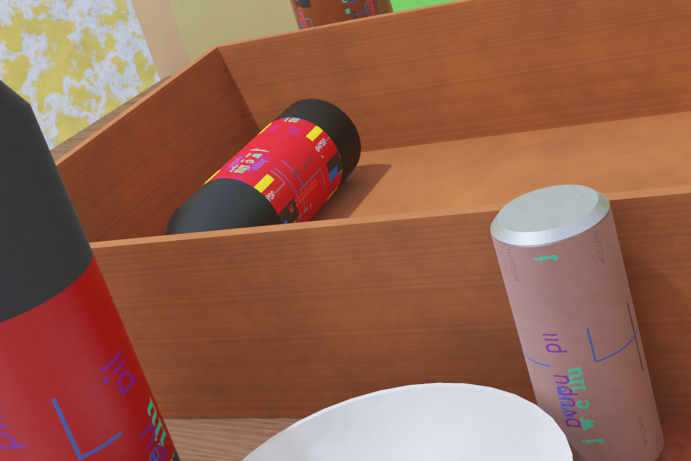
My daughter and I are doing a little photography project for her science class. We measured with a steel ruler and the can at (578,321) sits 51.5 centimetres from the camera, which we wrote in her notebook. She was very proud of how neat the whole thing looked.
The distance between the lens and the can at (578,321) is 51.5 centimetres.
